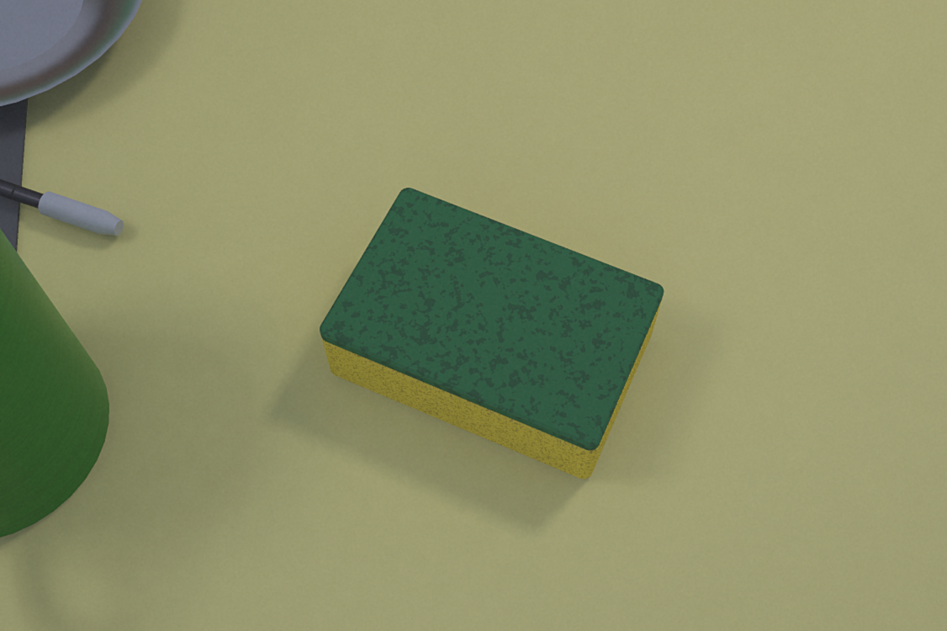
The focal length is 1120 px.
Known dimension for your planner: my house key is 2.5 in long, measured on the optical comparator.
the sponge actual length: 4.2 in
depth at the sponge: 15.6 in
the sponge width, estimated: 3 in
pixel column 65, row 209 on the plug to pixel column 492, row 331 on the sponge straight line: 7.1 in
